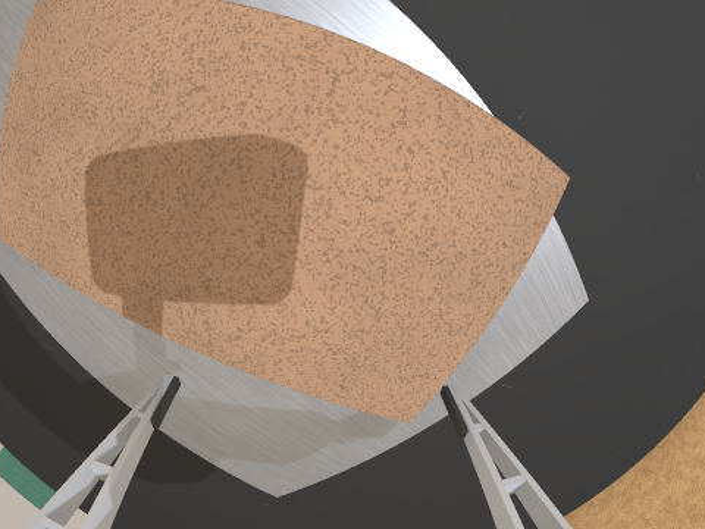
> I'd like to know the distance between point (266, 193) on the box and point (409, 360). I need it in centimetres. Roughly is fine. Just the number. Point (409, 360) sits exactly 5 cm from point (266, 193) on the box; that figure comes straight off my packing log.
5
